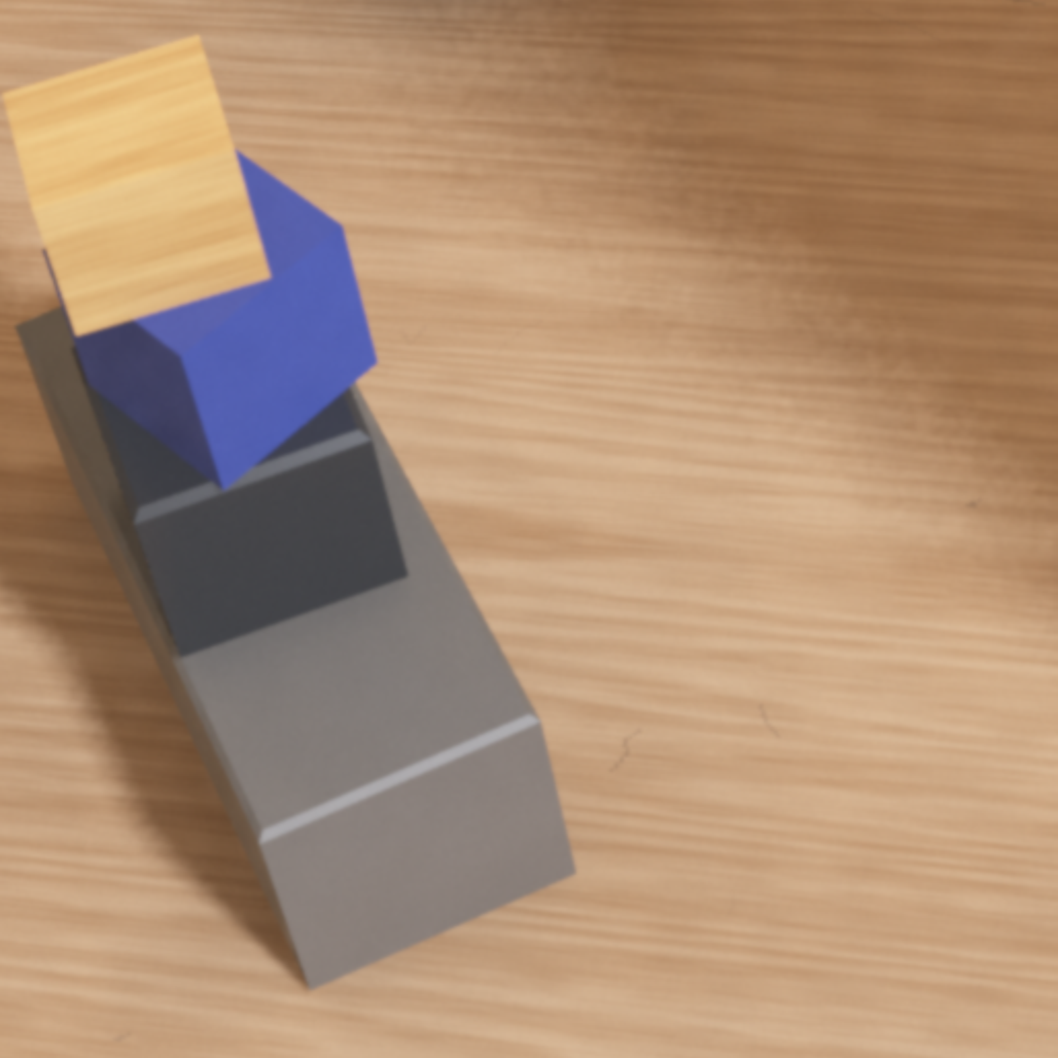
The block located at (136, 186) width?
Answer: around 2.6 centimetres
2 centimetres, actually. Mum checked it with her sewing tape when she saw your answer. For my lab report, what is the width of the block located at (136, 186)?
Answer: 2 centimetres
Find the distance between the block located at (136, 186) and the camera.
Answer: around 38.3 centimetres
